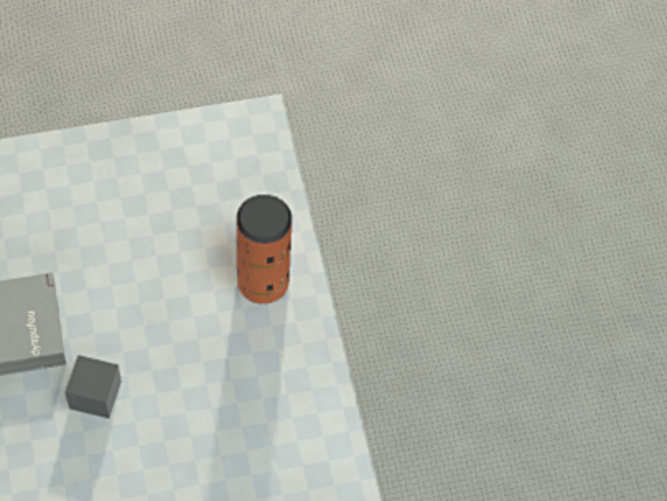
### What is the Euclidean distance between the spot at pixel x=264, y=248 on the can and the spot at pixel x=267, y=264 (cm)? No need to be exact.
About 3 centimetres

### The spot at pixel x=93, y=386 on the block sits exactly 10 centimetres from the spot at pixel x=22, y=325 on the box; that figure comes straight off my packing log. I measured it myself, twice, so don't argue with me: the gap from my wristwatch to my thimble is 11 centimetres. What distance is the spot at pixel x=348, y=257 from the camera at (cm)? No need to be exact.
About 232 centimetres

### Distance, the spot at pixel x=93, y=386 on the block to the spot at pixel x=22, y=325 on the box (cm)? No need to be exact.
10 centimetres

